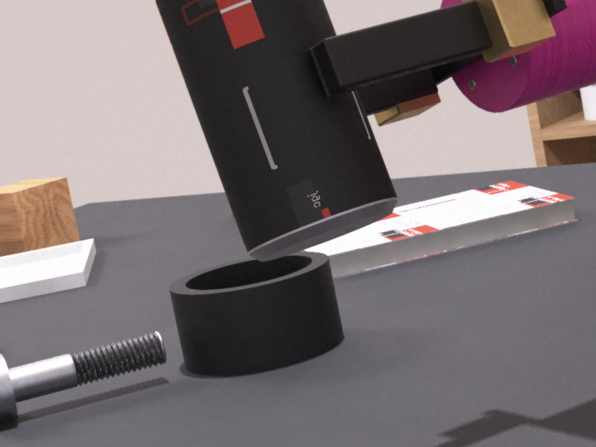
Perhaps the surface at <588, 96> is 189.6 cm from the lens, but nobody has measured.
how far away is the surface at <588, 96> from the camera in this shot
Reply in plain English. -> That's 262.3 cm.
